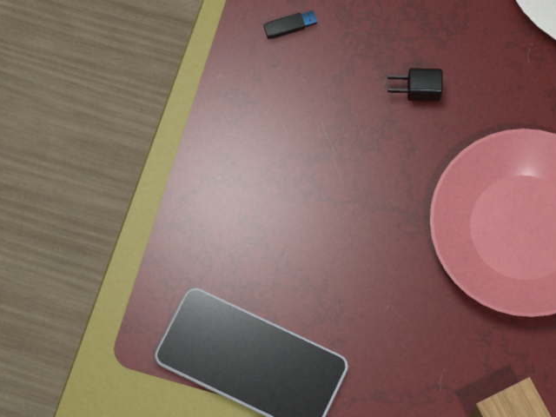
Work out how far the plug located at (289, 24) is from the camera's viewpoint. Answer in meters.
about 1.56 metres
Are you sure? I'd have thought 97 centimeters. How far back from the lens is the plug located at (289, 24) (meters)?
about 1.56 metres
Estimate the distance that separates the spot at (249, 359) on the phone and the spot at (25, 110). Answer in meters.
about 0.85 metres
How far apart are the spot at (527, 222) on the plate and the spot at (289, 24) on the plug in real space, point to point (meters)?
about 0.28 metres
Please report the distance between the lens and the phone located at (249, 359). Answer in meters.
about 1.48 metres
